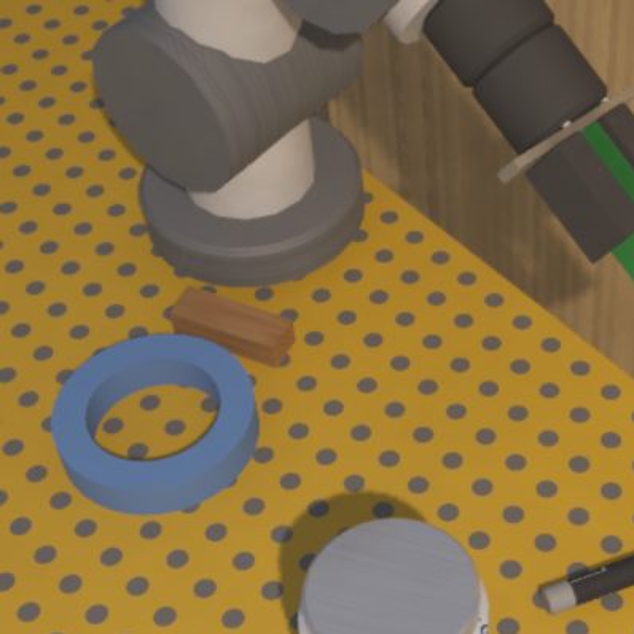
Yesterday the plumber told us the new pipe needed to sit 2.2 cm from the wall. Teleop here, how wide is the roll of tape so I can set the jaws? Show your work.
Distance from the camera: about 84.4 cm
Edges: (59, 456), (252, 392)
Size in pixels = sqrt((252 - 59)^2 + (456 - 392)^2) = 203 px
Focal length: about 1500 px
Real size = distance from the camera * size in pixels / focal length = 84.4 * 203 / 1500 = 11.4 cm
